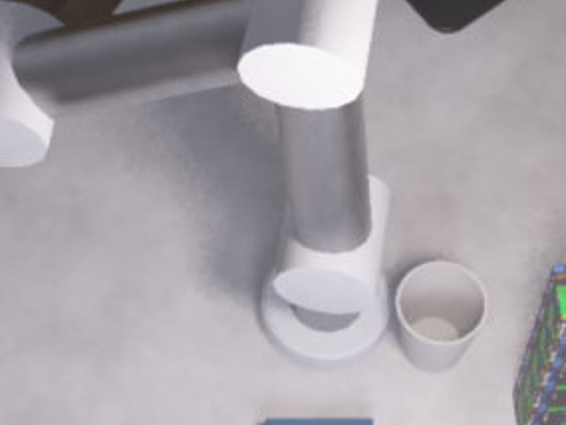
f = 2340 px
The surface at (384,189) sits 220 cm from the camera.
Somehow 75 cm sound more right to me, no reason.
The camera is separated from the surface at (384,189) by 220 cm.
